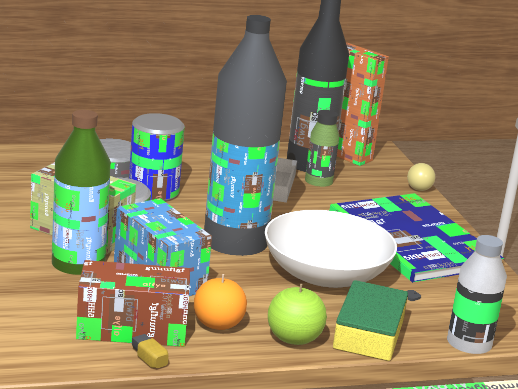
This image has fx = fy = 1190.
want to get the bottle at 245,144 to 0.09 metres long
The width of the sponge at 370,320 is 0.07 metres.
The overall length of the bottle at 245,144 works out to 0.32 metres.
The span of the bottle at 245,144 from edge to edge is 0.09 metres.
